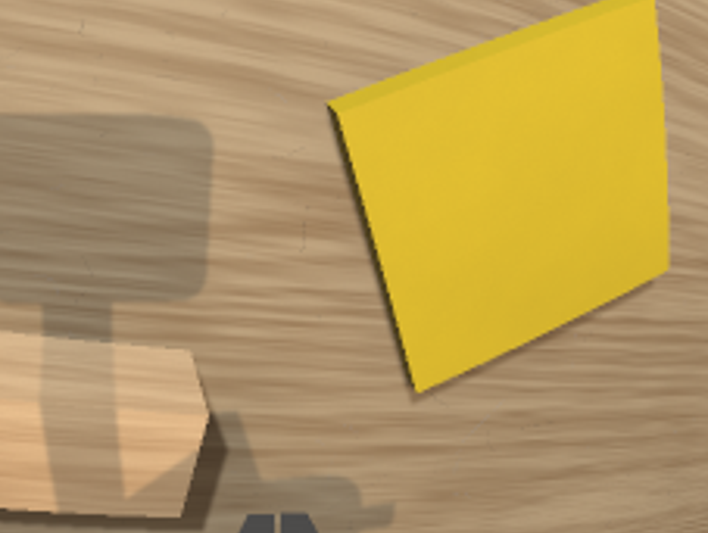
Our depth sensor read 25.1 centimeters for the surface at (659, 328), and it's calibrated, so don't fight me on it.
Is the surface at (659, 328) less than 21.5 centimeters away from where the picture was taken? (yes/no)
no
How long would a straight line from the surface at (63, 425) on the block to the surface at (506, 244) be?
I get 11.6 centimeters.
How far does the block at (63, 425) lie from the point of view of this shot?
15.9 centimeters.
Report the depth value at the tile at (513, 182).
18.9 centimeters.
